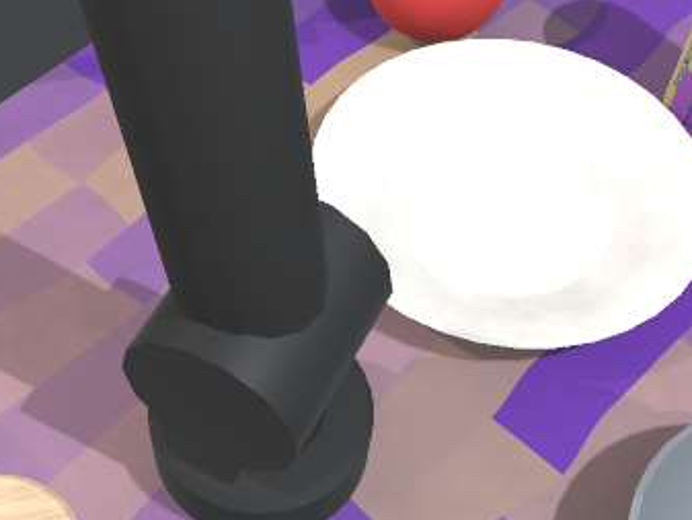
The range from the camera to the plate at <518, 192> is 22in.
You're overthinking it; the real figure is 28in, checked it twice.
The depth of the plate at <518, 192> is 28in.
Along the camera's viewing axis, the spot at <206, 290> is 17.2in out.
